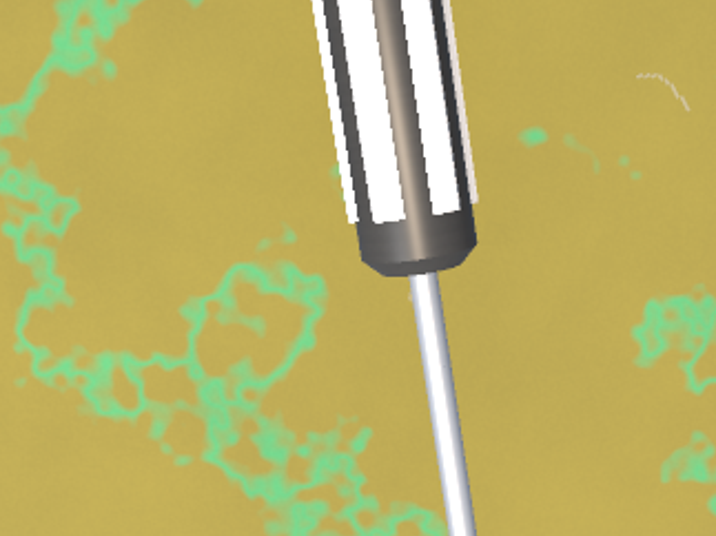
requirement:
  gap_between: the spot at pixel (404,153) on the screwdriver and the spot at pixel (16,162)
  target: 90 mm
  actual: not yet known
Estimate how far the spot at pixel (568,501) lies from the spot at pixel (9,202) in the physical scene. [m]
approximately 0.118 m

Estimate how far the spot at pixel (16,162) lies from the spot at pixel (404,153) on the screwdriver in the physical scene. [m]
approximately 0.074 m

